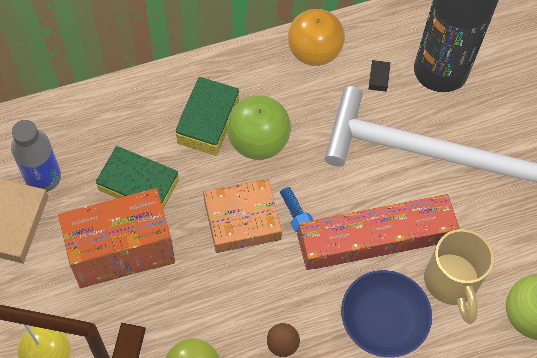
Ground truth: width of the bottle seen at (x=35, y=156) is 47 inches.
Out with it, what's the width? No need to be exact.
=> About 2 inches, going by the photo. Is 47 inches a typo?
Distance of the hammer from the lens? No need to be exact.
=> Depth: 50 inches.
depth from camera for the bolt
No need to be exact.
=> I'd estimate 48 inches.
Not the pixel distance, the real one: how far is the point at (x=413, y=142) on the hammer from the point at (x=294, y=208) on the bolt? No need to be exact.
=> ~7 inches
